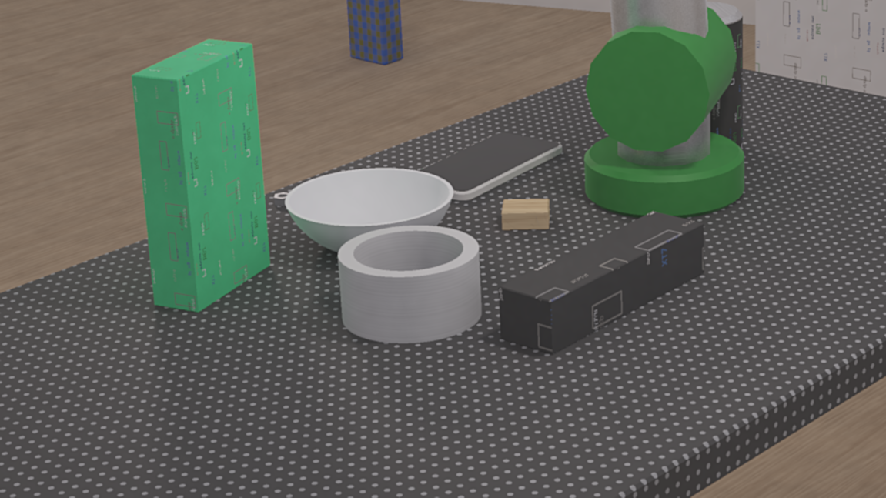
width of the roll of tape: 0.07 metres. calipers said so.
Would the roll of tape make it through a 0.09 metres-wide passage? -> yes
